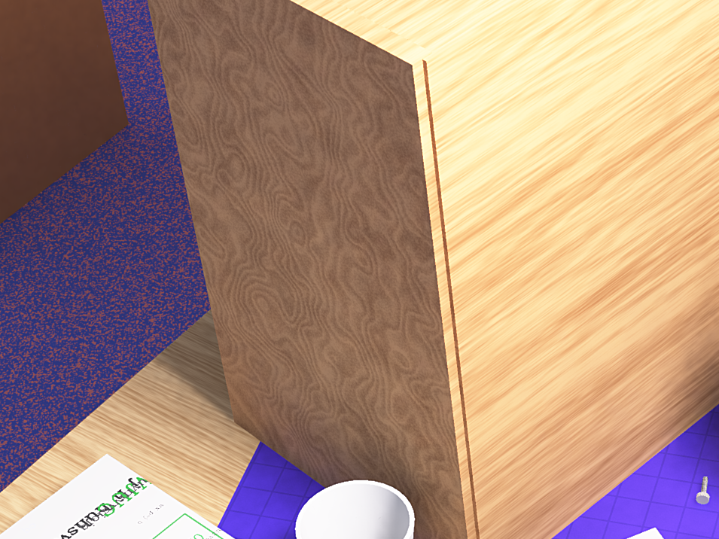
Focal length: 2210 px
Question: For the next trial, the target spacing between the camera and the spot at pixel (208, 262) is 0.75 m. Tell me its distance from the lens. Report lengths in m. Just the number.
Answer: 1.63

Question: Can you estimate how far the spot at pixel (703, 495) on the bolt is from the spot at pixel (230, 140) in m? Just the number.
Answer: 0.44

